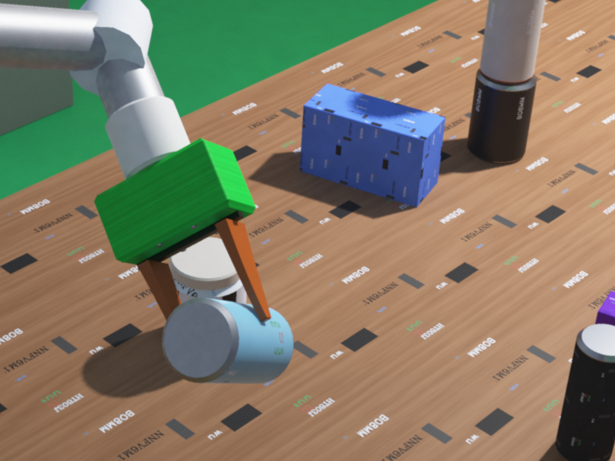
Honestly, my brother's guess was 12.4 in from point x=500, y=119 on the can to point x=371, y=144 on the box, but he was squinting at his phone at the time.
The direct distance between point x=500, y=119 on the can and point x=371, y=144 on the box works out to 7 in.
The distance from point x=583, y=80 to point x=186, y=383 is 33.3 in.
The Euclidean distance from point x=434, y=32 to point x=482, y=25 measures 3.1 in.
